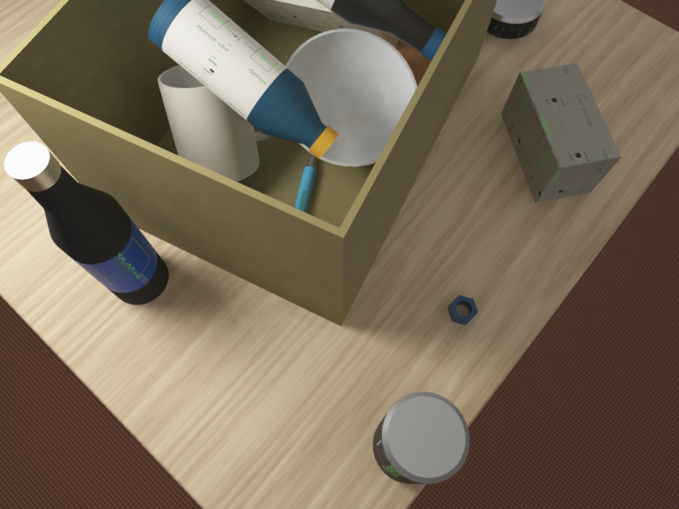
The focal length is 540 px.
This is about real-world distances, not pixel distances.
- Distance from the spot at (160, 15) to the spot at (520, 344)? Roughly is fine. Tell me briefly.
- Somewhere around 46 centimeters.
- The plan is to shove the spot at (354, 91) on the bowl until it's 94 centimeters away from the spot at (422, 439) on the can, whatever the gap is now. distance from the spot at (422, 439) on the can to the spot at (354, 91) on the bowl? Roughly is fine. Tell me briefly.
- ~39 centimeters
